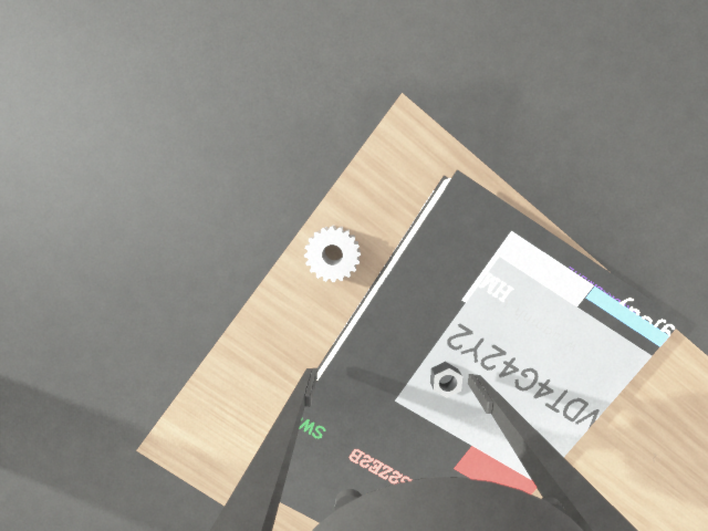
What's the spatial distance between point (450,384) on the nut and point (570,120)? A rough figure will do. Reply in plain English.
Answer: The straight-line distance between point (450,384) on the nut and point (570,120) is 0.14 metres.
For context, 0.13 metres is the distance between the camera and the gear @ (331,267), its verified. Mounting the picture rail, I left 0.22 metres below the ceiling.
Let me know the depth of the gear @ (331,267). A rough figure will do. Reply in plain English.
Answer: The depth of the gear @ (331,267) is 0.13 metres.
